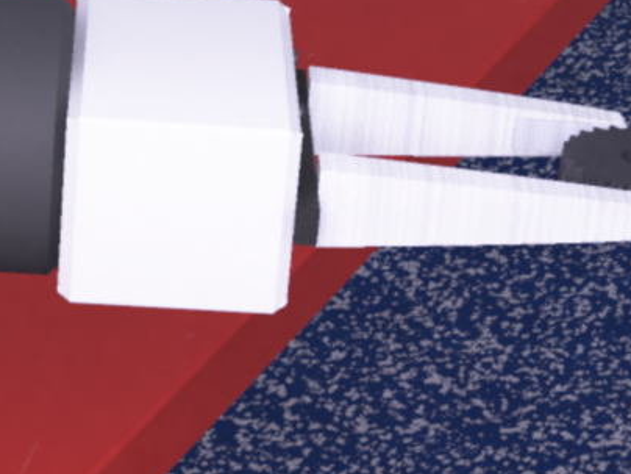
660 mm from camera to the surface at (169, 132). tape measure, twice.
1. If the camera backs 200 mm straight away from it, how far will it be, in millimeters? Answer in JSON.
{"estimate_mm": 860}
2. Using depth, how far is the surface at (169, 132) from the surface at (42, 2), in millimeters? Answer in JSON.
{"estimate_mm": 57}
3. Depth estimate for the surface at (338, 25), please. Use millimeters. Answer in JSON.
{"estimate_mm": 1204}
